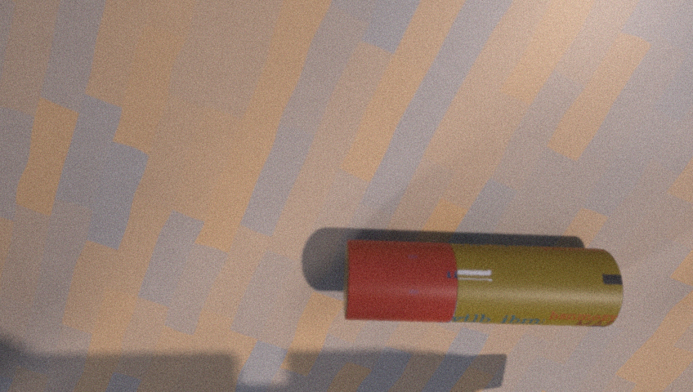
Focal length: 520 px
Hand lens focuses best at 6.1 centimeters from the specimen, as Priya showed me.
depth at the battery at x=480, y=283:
12.8 centimeters
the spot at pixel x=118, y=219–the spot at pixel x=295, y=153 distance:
5.2 centimeters
